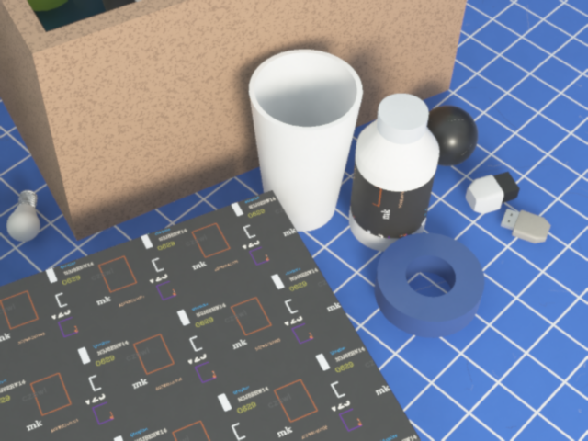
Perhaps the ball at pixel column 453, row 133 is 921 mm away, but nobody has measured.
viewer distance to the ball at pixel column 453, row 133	714 mm.
